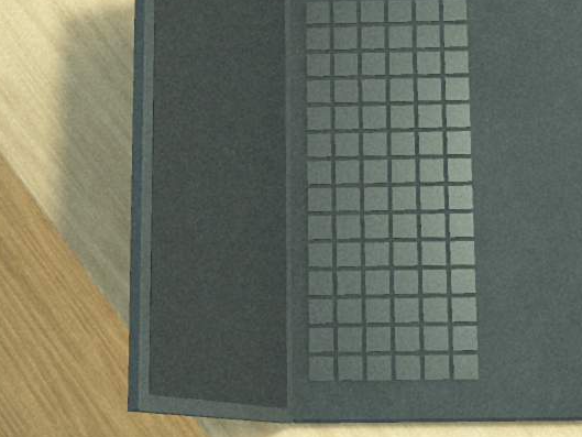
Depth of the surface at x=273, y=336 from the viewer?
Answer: About 82.6 cm
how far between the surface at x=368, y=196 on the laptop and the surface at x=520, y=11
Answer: About 16.8 cm
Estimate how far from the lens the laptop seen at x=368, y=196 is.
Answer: About 86.8 cm
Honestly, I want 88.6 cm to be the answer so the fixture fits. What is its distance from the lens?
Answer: About 86.8 cm
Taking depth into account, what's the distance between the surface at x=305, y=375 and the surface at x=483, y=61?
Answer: About 24.8 cm
